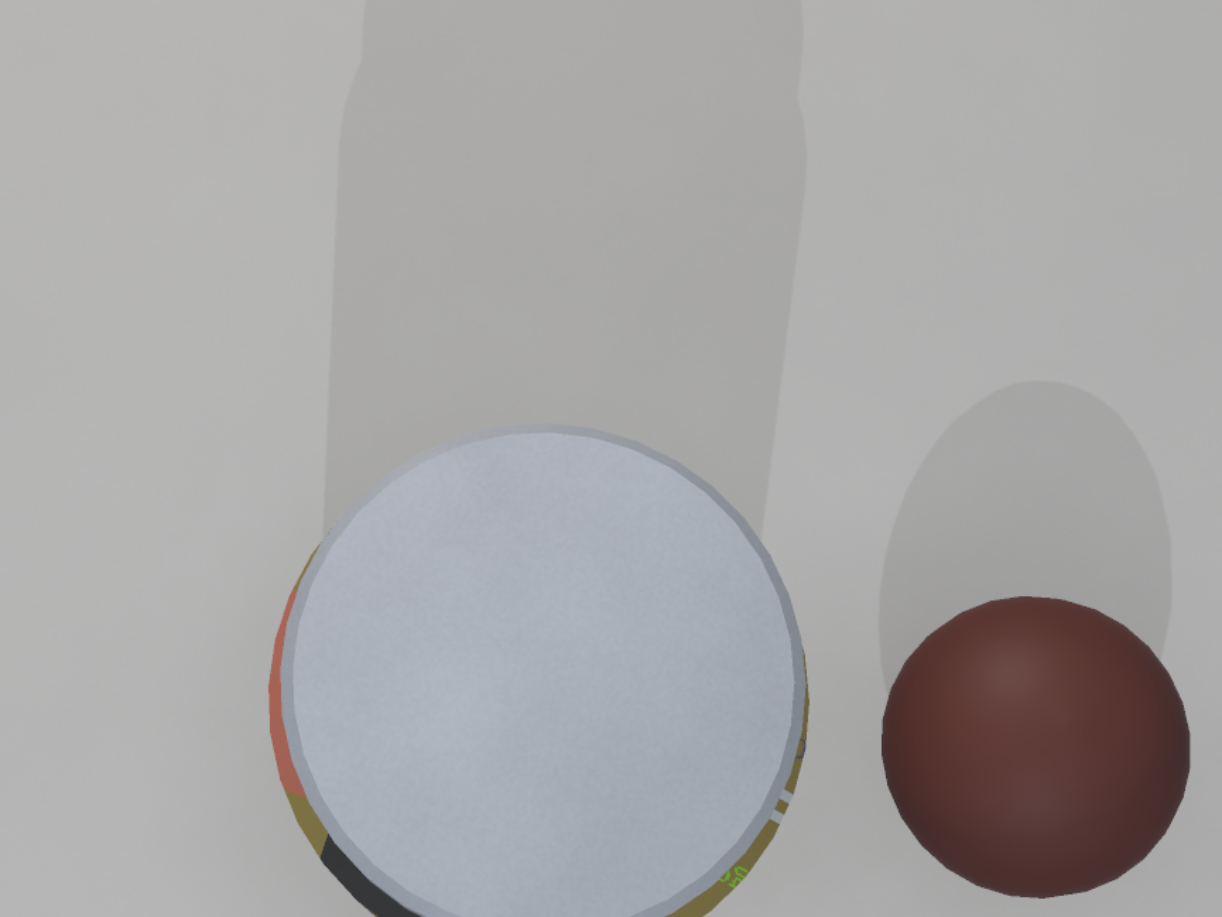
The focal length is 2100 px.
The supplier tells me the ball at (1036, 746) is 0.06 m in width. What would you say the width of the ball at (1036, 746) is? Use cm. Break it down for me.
True size: about 6.0 cm, as given
No estimate is needed, so the answer is 6.0 cm.
